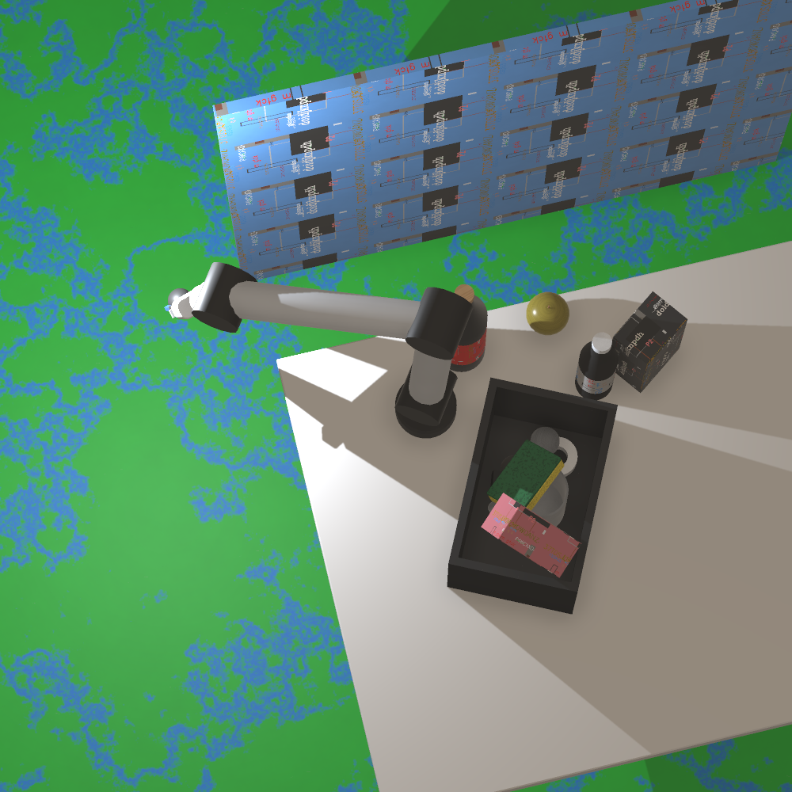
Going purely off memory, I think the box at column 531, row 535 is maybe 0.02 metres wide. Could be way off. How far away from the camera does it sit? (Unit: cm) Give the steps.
True span ≈ 6.1 cm
Edges: (520, 552), (542, 518)
Span in the image = √((542 − 520)² + (552 − 518)²) = 40 px
Focal length ≈ 3240 px
Depth = focal length × true span / span in the image = 3240 × 6.1 / 40 = 494.1 cm
